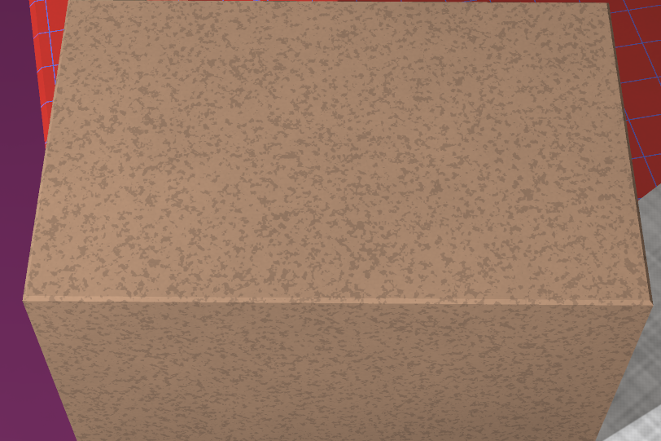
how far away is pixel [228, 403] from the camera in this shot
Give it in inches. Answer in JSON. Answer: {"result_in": 12.5}
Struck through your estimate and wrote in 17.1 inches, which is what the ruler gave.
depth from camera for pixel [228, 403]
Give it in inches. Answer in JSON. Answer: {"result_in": 17.1}
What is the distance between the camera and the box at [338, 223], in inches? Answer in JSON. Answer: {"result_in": 15.4}
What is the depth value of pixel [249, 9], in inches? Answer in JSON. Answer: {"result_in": 17.2}
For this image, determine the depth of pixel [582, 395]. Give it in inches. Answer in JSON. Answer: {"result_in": 16.8}
